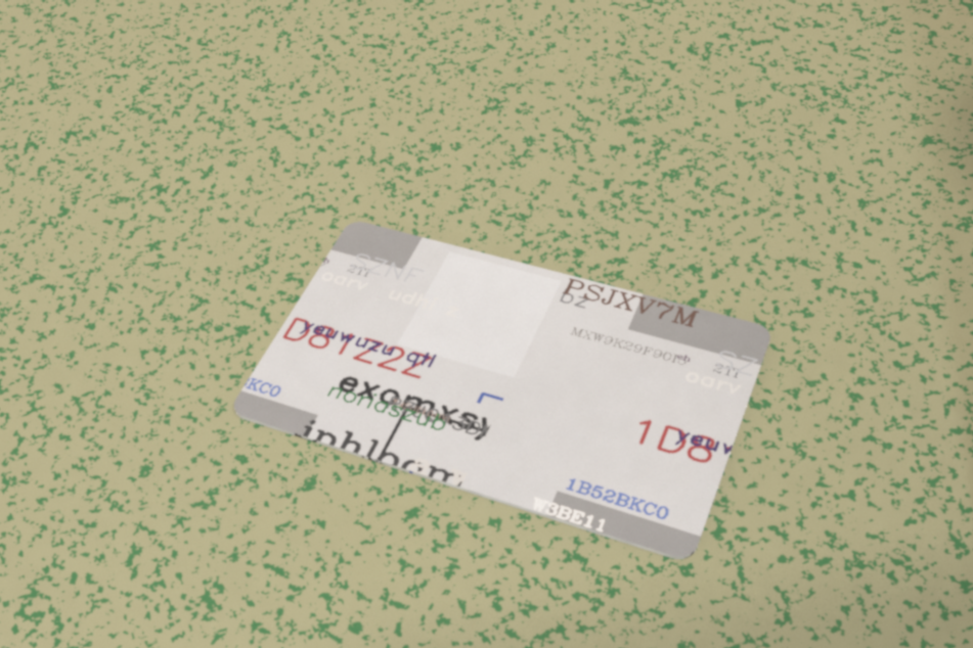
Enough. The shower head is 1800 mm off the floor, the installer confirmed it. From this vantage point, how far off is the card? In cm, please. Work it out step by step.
True size ≈ 8.6 cm
Endpoints: (296, 305), (732, 446)
Size in the image = √((732 − 296)² + (446 − 305)²) = 458 px
Focal length ≈ 1300 px
Distance = focal length × true size ÷ size in the image = 1300 × 8.6 ÷ 458 = 24.4 cm
